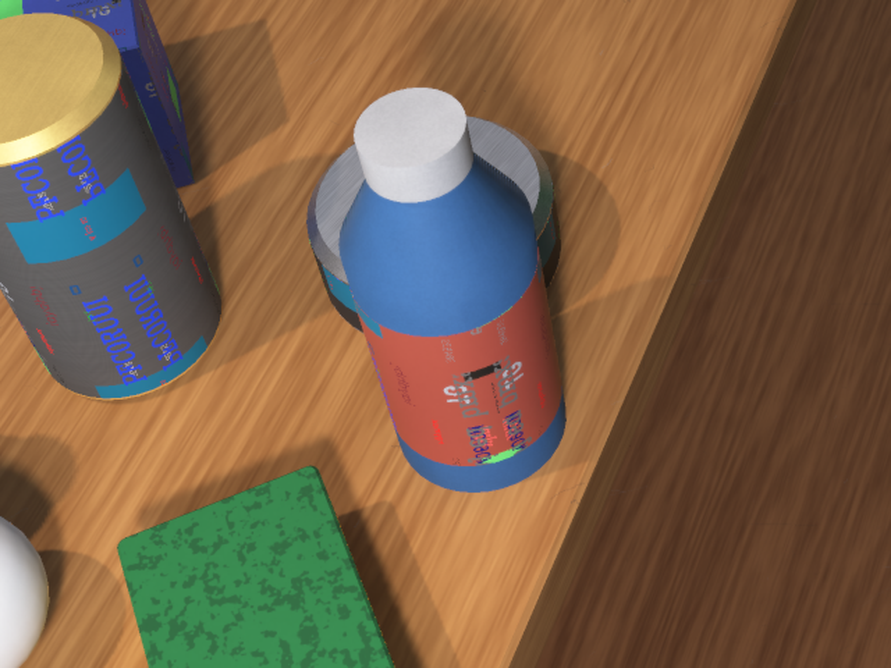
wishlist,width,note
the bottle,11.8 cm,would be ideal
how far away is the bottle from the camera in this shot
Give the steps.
Physical size ≈ 5.4 cm
Endpoints: (356, 308), (542, 271)
Apparent size = √((542 - 356)² + (308 - 271)²) = 190 px
Focal length ≈ 1600 px
Depth = focal length × physical size / apparent size = 1600 × 5.4 / 190 = 45.5 cm
